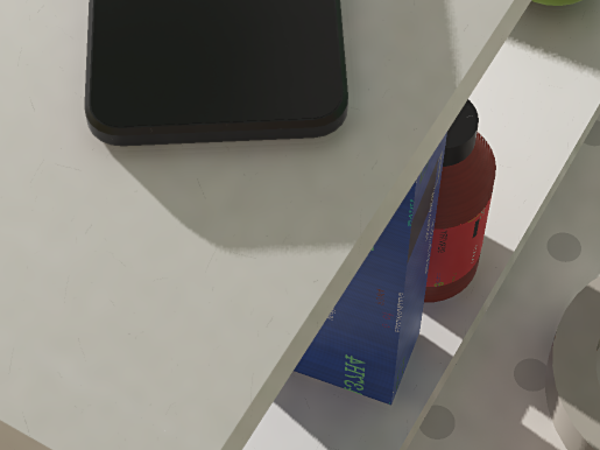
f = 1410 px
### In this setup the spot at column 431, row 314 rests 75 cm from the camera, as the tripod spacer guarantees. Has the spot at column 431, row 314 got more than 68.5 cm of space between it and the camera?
yep

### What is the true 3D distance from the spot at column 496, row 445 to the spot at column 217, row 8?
I get 34.3 cm.

